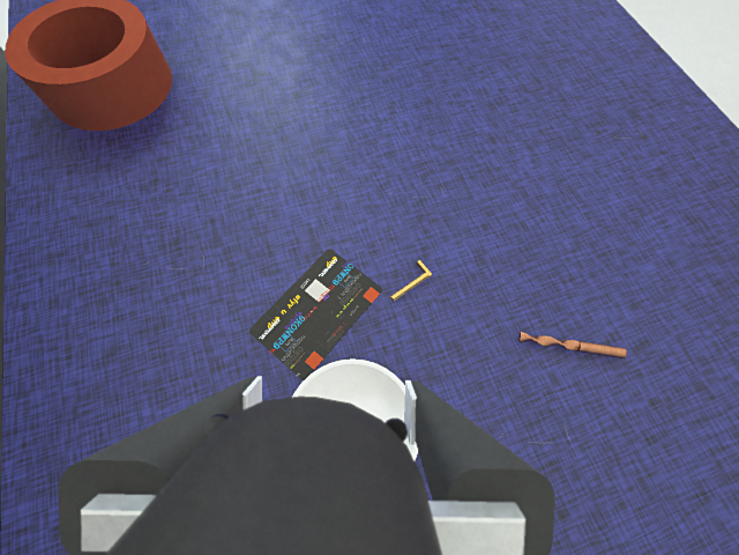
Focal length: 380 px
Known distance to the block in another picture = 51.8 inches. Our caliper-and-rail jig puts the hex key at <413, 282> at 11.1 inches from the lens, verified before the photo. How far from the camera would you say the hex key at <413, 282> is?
11.1 inches
